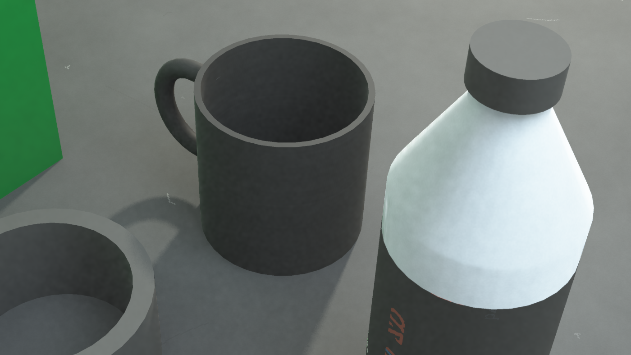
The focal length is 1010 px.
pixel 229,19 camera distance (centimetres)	64.4
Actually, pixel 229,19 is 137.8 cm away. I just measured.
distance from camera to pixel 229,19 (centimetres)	137.8
